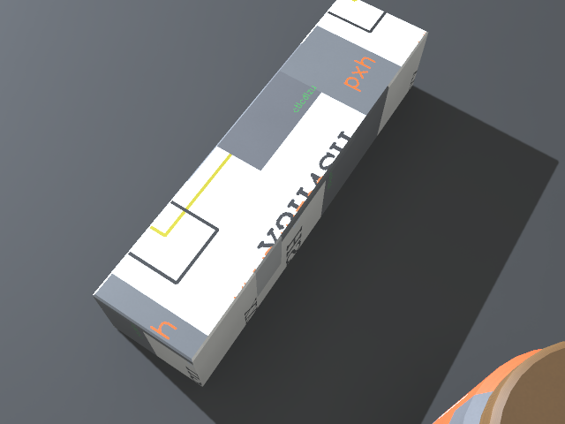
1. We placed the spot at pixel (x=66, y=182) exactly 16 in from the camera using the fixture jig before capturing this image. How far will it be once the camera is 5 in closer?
11 in
